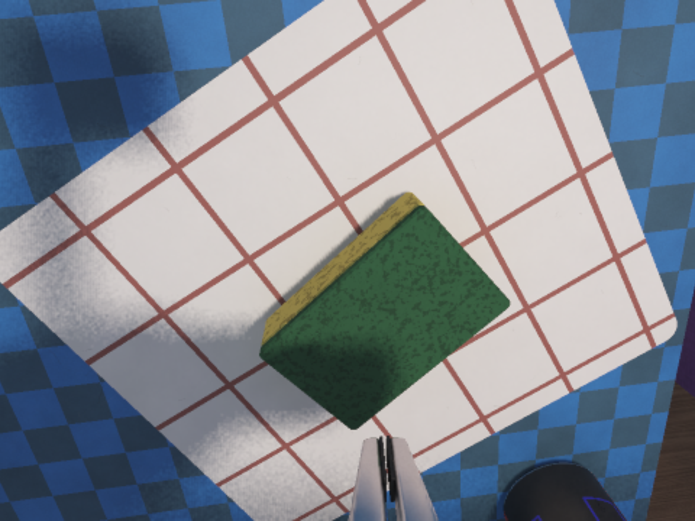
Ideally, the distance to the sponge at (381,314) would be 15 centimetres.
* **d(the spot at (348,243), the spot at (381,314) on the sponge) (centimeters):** 4.3
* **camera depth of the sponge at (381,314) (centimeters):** 20.2
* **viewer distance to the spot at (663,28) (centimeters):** 19.8
